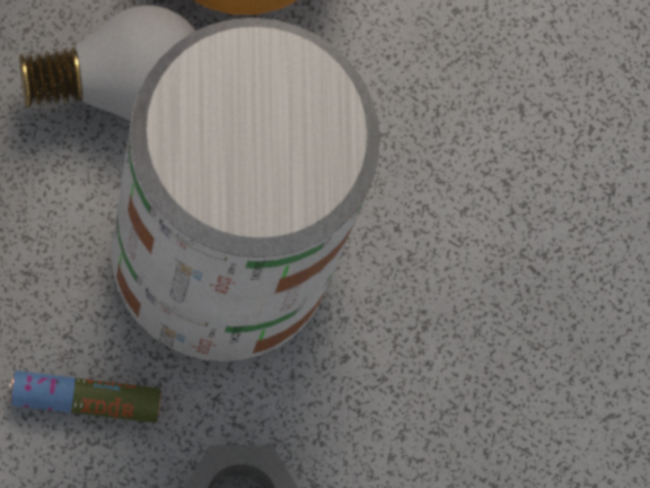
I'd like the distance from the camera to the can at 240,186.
Estimated at 780 millimetres.
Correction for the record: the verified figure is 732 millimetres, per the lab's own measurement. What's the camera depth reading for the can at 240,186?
The answer is 732 millimetres.
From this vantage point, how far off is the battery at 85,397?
It's 826 millimetres away.
